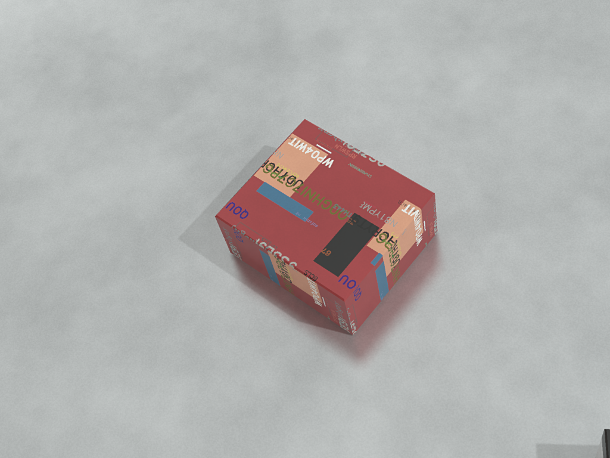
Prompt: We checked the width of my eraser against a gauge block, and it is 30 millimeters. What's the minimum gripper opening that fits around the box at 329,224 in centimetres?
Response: 8.8

